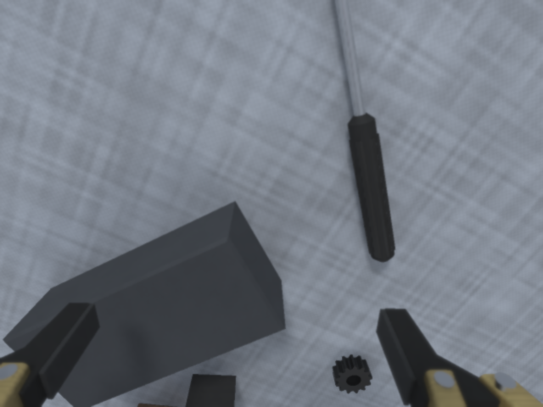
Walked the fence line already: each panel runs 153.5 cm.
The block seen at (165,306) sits 14 cm from the camera.
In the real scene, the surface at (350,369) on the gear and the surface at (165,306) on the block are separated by 12.1 cm, point to point.
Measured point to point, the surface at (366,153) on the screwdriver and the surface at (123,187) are 11.3 cm apart.
